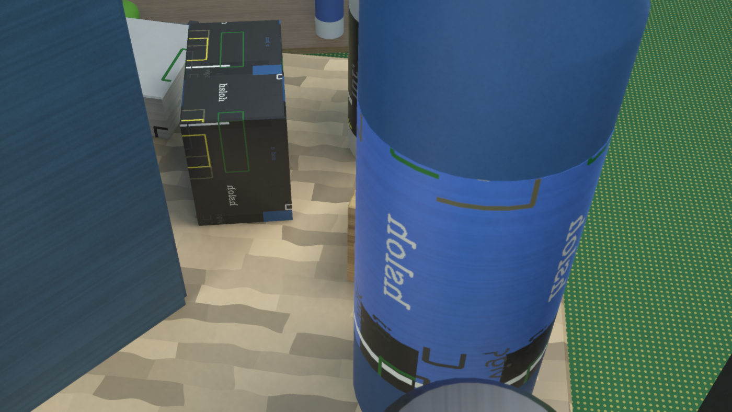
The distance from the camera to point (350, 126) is 43.3 cm.
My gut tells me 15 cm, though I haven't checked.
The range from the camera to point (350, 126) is 43.3 cm.
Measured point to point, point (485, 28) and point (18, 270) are 19.2 cm apart.
